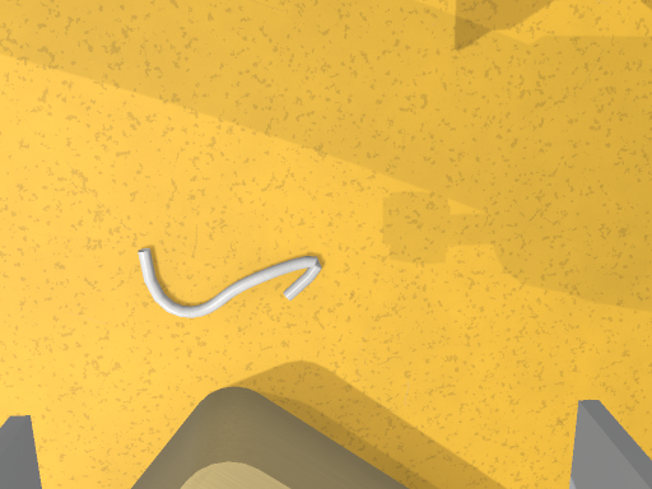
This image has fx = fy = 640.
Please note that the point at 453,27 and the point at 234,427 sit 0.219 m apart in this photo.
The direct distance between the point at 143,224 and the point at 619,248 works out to 0.25 m.
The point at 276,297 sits 0.335 m from the camera.
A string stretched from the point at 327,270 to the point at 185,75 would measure 0.12 m.
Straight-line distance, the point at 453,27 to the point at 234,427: 0.219 m.
